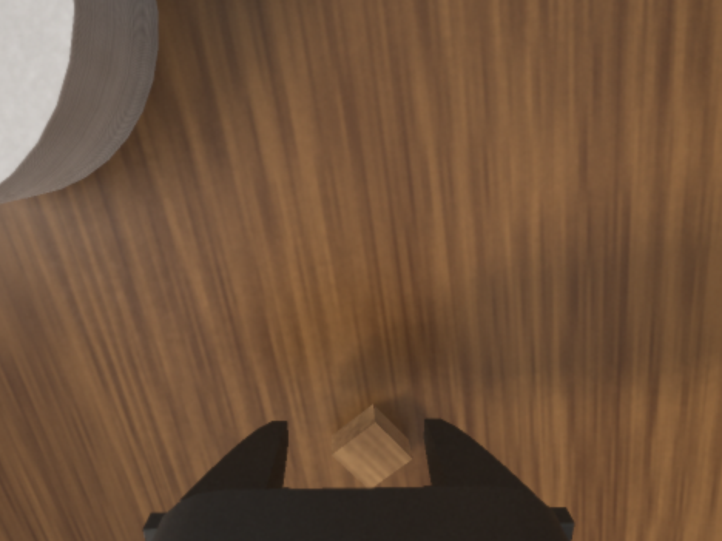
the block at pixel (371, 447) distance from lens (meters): 0.176
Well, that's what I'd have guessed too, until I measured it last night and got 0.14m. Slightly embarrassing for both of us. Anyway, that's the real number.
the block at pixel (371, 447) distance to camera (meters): 0.14
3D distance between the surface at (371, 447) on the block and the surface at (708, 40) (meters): 0.14
